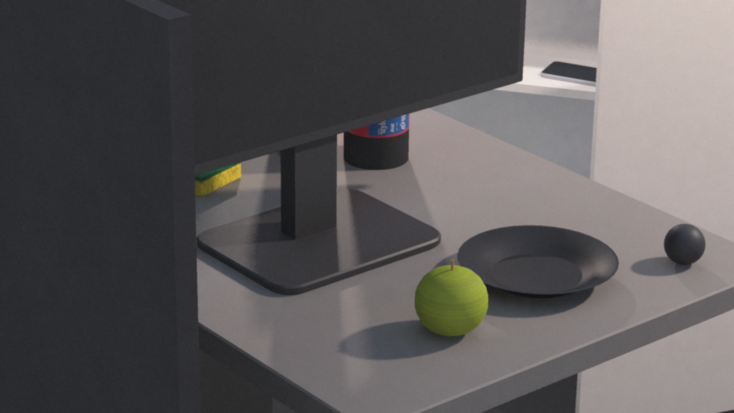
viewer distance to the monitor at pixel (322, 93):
2 m
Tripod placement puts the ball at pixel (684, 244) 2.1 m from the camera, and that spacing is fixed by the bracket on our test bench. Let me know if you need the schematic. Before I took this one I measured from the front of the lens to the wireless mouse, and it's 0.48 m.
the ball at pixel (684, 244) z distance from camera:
2.1 m
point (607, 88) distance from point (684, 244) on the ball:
1.3 m
